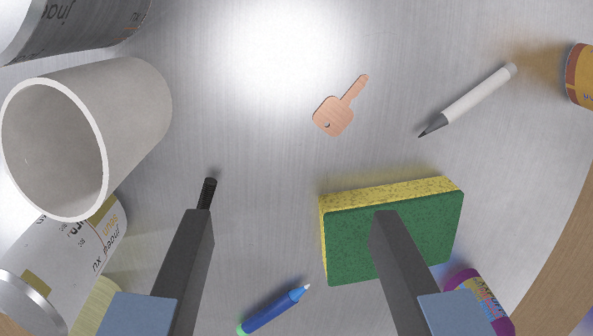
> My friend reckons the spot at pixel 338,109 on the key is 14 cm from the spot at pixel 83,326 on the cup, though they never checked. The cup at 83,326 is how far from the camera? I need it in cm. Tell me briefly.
Approximately 18.6 cm.
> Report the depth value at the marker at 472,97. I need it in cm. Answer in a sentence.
It's about 19.4 cm away.
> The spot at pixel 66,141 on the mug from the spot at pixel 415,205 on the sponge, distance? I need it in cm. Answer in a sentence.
They're about 24.9 cm apart.
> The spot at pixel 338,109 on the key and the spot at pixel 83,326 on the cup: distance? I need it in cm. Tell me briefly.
Straight line: 28.3 cm.
